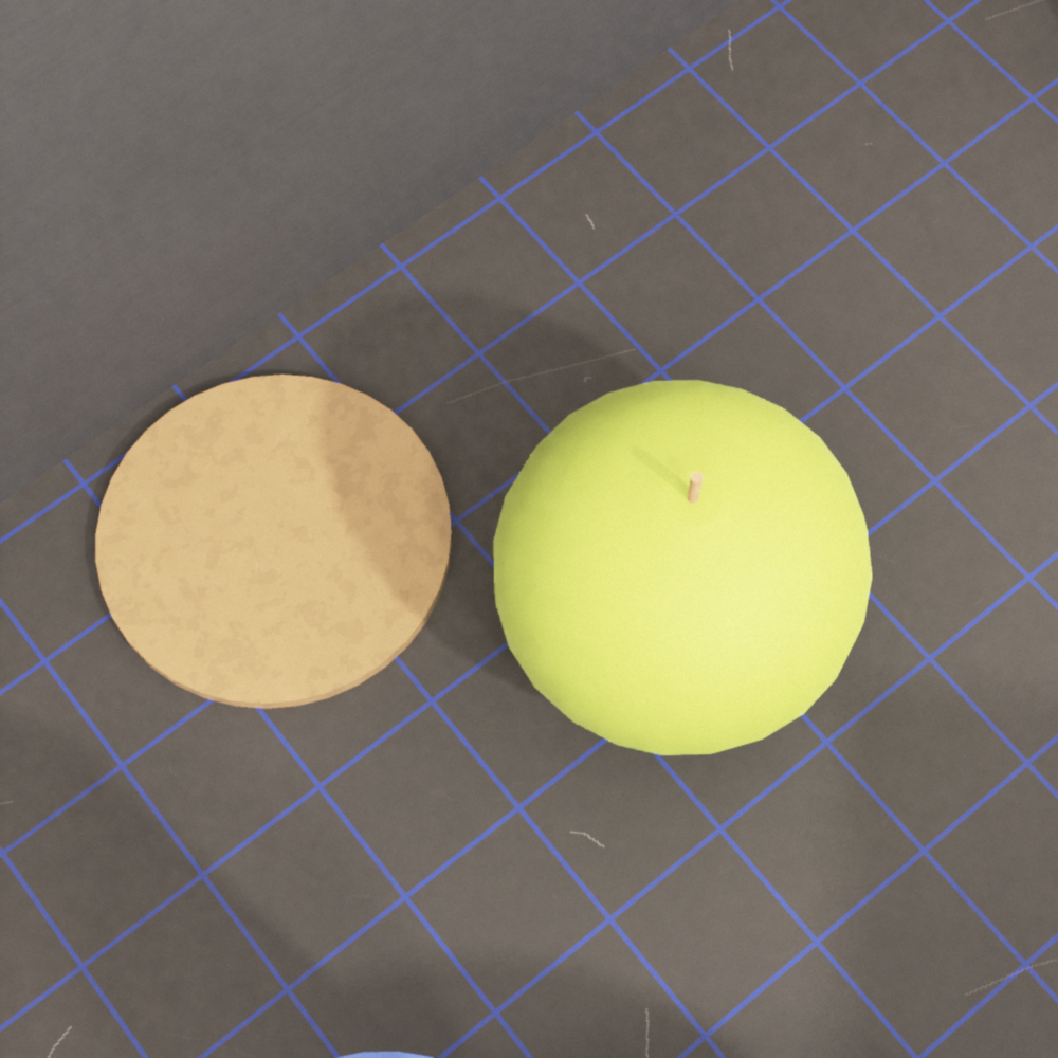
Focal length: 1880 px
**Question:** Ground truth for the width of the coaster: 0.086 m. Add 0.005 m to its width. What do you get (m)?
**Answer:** 0.091

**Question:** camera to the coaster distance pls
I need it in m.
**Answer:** 0.458

